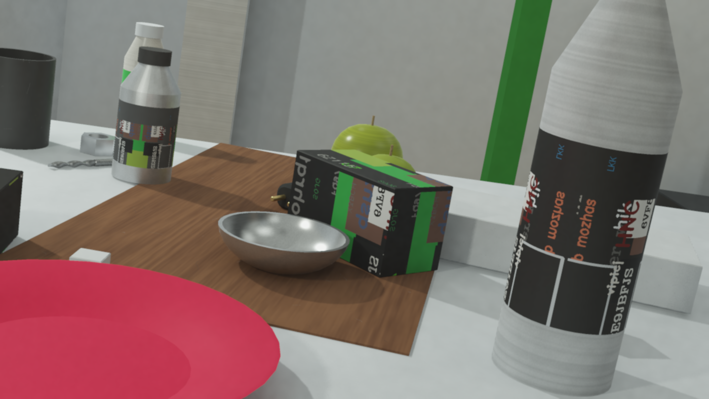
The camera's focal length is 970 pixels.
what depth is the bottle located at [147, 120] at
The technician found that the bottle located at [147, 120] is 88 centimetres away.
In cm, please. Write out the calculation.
Depth ≈ 88.0 cm (as stated)
Answer: 88.0 cm
